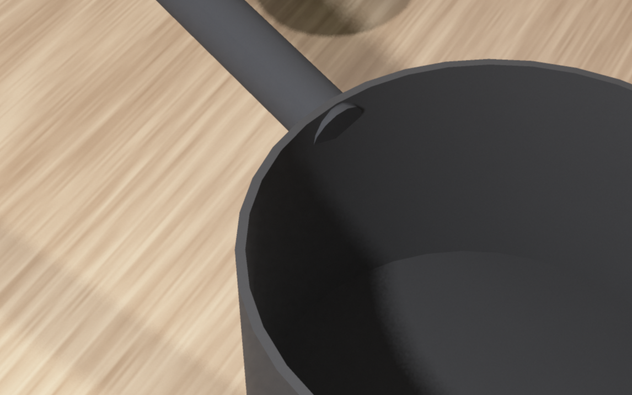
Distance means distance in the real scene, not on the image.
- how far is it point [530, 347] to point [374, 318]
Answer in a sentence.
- I get 58 millimeters.
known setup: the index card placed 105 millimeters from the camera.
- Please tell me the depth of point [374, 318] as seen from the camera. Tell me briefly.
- Roughly 444 millimeters.
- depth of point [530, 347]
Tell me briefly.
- Maybe 436 millimeters.
